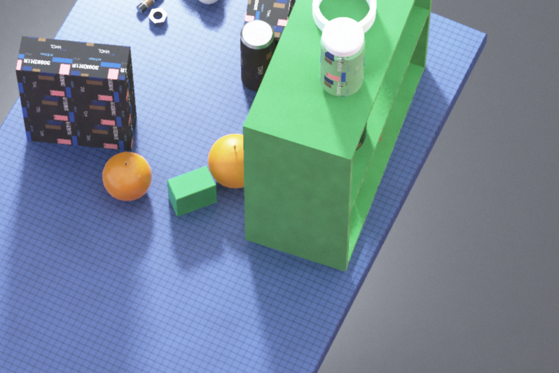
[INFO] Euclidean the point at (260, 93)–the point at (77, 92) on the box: 35 cm.
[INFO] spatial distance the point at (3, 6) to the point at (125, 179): 121 cm.
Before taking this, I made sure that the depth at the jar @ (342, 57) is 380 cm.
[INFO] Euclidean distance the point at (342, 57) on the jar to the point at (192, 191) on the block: 46 cm.
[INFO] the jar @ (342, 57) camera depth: 380 cm.
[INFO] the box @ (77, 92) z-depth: 411 cm.
